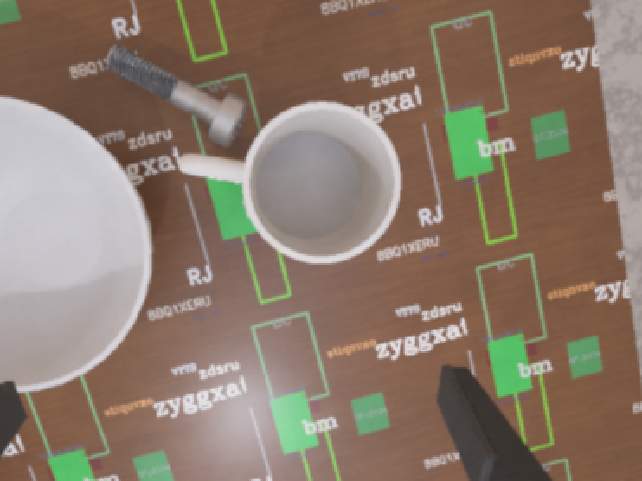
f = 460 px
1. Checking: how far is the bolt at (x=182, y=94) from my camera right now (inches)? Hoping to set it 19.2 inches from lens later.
10.4 inches
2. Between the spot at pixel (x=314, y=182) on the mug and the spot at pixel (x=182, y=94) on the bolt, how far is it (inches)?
3.7 inches
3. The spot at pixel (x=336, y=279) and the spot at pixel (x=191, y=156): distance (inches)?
5.2 inches
